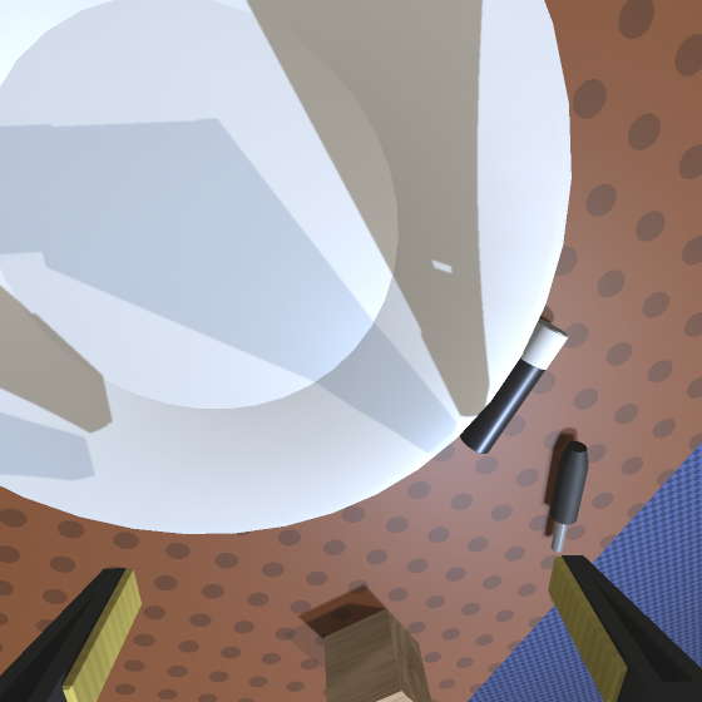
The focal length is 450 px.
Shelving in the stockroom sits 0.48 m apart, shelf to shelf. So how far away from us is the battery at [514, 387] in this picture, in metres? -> 0.13 m
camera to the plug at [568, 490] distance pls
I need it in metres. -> 0.153 m
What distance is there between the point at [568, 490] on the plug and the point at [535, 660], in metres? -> 2.274 m
